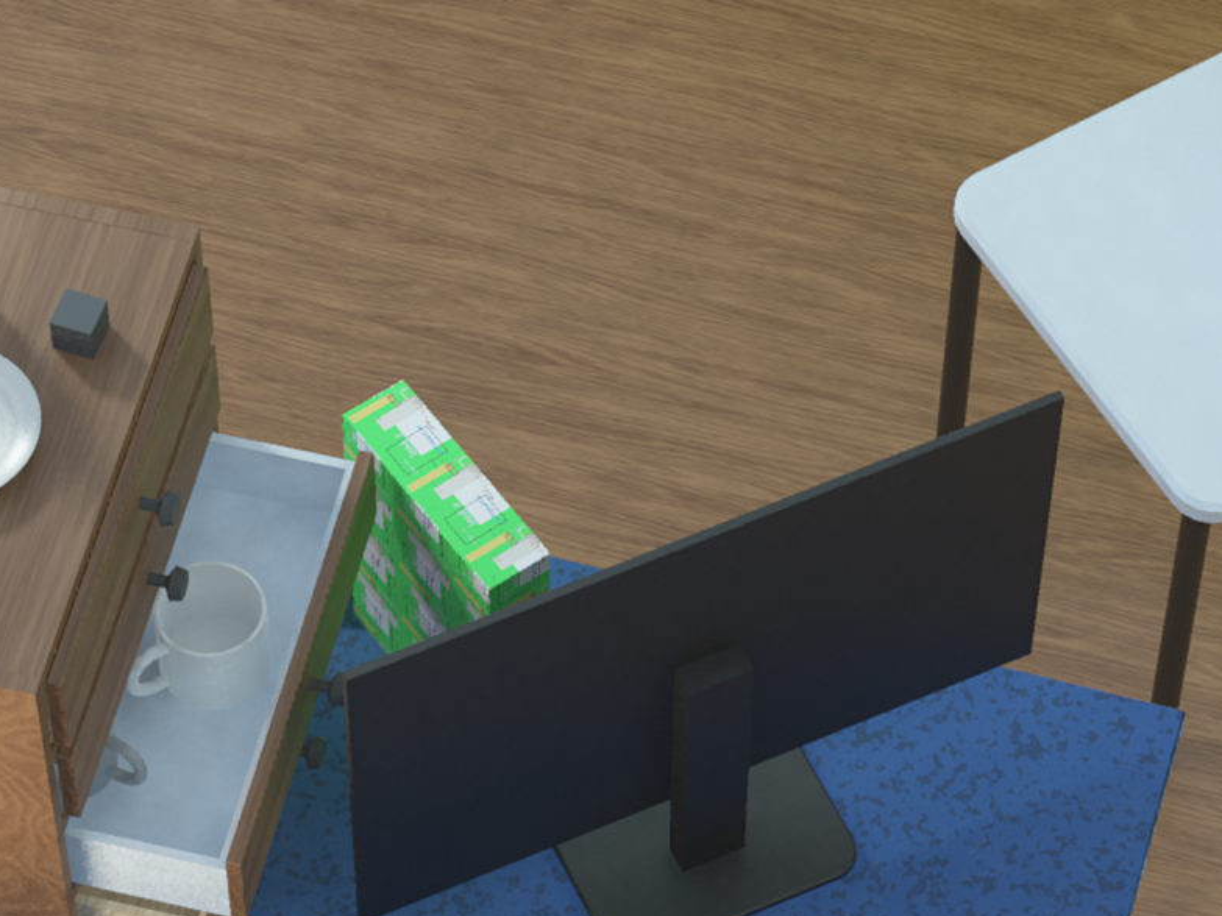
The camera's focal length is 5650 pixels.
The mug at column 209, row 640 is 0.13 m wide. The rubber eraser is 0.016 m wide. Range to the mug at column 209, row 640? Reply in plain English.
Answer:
The depth is 5.75 m.
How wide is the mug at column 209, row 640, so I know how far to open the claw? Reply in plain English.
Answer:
I'll go with the given 0.13 m.
